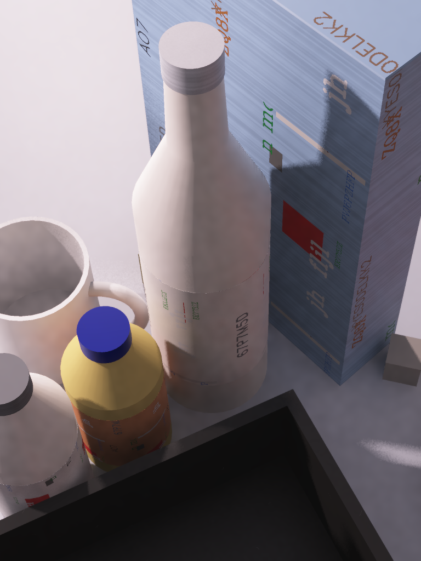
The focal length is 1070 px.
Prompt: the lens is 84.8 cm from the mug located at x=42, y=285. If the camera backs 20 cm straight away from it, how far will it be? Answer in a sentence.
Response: That comes to 104.8 cm.

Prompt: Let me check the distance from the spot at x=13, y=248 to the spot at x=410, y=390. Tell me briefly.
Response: Straight line: 31.4 cm.

